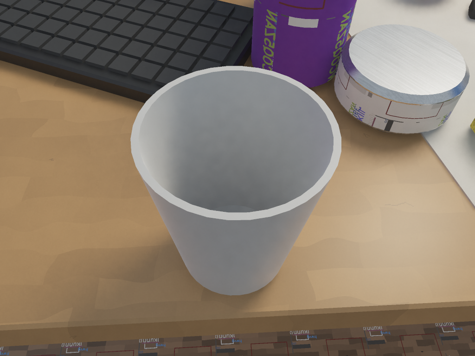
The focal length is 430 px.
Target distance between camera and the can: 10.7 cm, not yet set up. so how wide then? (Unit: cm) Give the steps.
Distance ≈ 28.2 cm
Endpoints: (338, 64), (461, 94)
Span in the image = √((461 - 338)² + (94 - 64)²) = 127 px
True span = distance × span in the image / focal length = 28.2 × 127 / 430 = 8.3 cm
